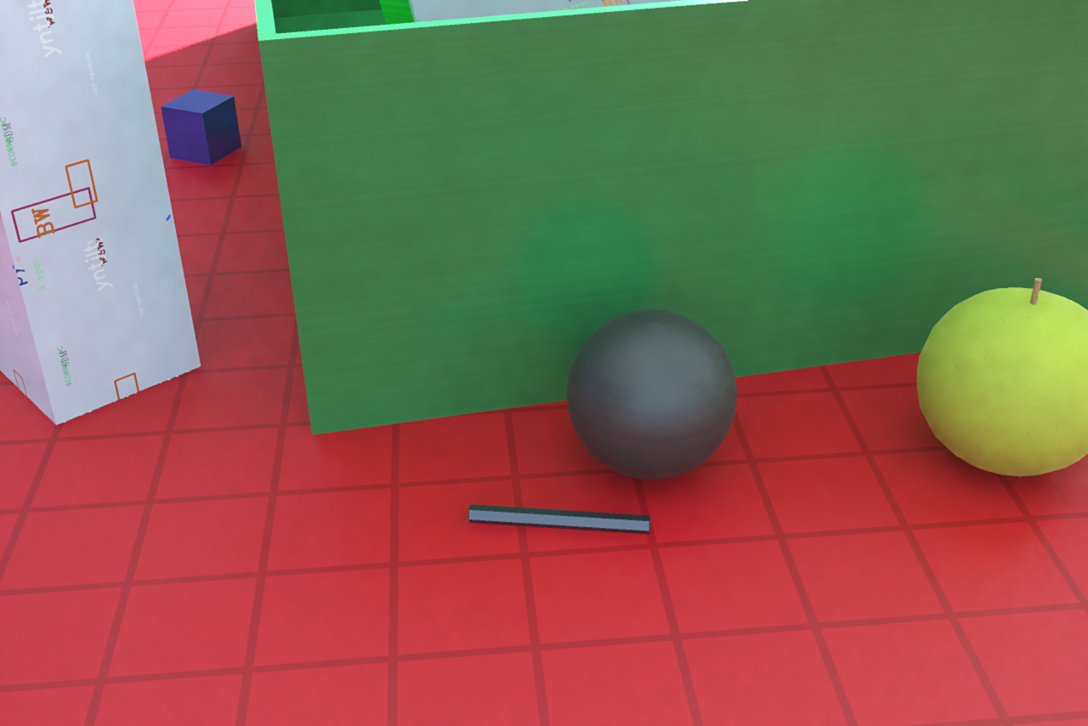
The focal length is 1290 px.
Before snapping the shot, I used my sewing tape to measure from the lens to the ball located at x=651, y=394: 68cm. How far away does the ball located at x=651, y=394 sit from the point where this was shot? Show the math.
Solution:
Distance = 68.0 cm (as stated)
There's nothing to calculate: the depth is 68.0 cm.
